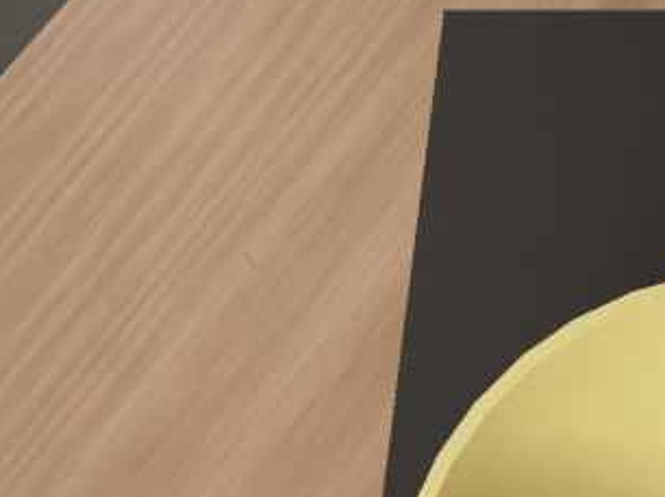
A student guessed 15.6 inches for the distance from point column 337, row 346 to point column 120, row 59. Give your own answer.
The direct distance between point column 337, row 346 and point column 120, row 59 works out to 4.6 inches.
